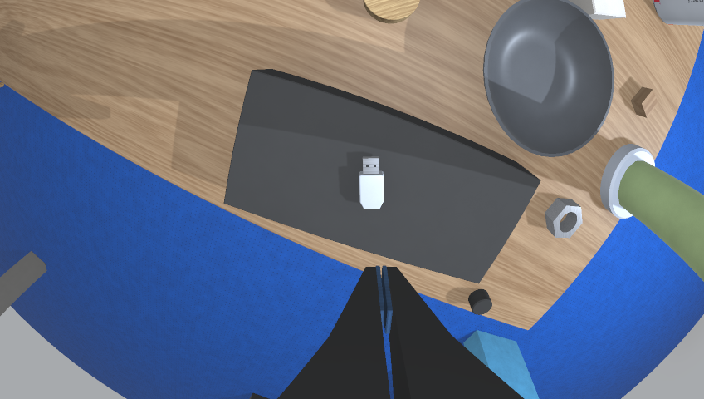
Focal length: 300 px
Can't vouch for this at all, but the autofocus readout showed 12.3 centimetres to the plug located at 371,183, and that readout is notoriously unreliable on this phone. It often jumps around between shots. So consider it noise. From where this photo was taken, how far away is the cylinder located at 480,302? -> ~31.6 centimetres
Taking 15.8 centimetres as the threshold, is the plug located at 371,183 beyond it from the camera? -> Yes
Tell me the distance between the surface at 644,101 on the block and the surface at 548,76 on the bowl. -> ~13.5 centimetres
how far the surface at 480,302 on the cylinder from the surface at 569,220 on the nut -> ~13.9 centimetres
